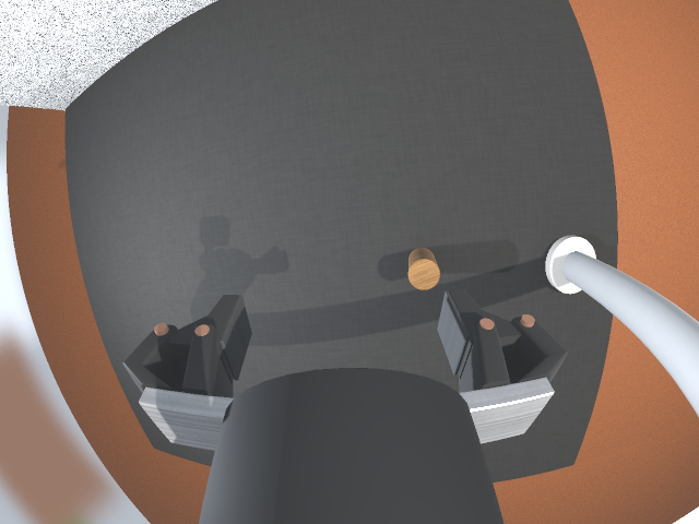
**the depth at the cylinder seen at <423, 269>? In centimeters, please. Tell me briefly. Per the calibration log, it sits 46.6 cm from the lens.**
Relative to the camera, the cylinder seen at <423, 269> sits at a depth of 46.6 cm.

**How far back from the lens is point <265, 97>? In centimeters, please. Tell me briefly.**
The depth of point <265, 97> is 55.1 cm.

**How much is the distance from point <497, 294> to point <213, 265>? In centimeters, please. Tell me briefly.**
The Euclidean distance from point <497, 294> to point <213, 265> measures 61.5 cm.

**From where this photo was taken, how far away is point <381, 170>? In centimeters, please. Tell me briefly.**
In camera coordinates, point <381, 170> has a depth of 54.4 cm.

